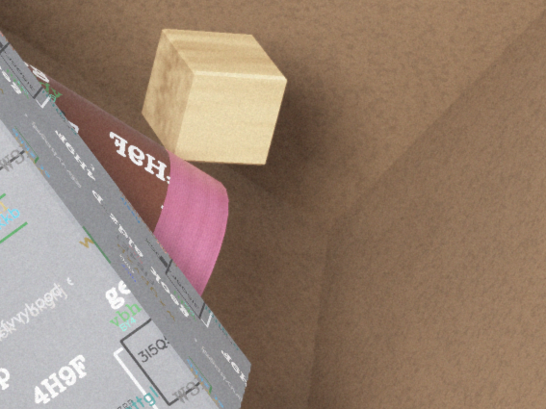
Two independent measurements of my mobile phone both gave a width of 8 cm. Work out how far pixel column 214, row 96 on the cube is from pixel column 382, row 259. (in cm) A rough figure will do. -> 9
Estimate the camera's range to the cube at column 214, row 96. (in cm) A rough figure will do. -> 69
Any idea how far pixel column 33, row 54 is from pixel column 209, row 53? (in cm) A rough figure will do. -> 10
